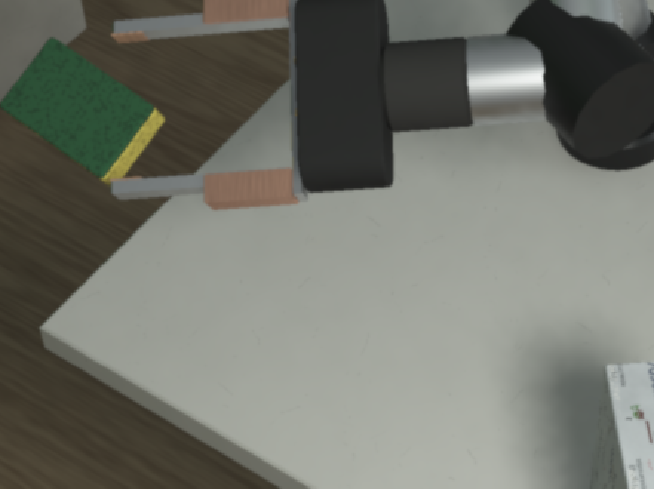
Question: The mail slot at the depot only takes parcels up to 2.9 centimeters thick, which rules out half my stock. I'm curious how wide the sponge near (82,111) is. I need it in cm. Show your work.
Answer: Depth ≈ 106.2 cm
Opposite edges: (57, 147), (108, 75)
Apparent span = sqrt((108 - 57)^2 + (147 - 75)^2) = 88 px
Focal length ≈ 1660 px
Real span = depth * apparent span / focal length = 106.2 * 88 / 1660 = 5.6 cm
